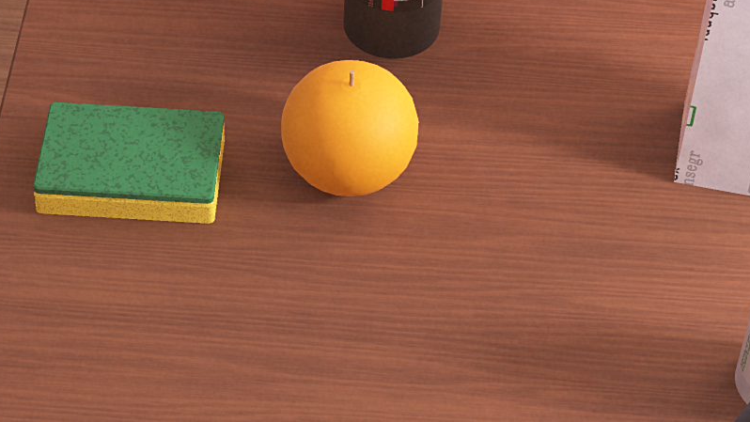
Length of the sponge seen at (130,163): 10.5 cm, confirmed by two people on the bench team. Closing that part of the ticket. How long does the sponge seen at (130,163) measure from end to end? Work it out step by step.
Actual size ≈ 10.5 cm (from the question)
So the length is 10.5 cm.
